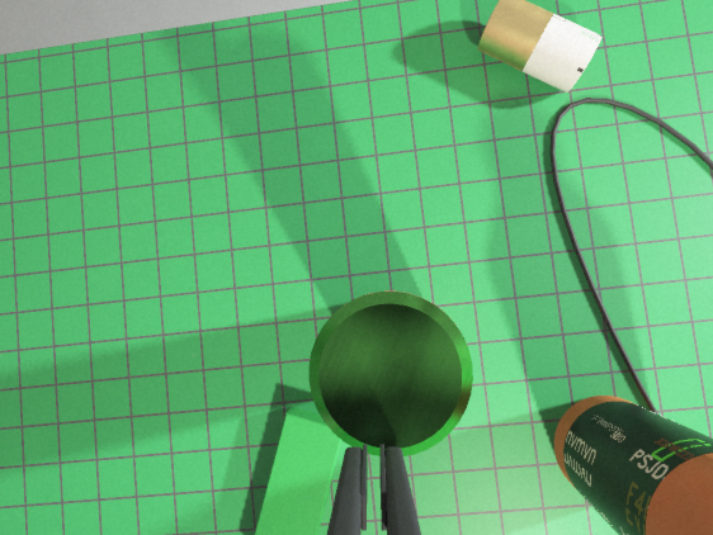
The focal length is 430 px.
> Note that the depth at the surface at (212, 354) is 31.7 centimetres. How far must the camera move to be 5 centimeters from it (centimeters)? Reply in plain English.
Going by the figure you gave, it's 26.7 centimeters.
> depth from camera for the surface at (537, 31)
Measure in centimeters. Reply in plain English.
The camera is 27.4 centimeters from the surface at (537, 31).
